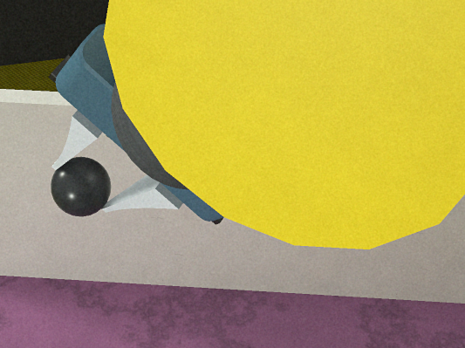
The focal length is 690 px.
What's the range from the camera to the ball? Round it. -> 44 cm.
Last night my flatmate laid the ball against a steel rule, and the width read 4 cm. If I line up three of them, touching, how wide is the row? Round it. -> 12 cm.
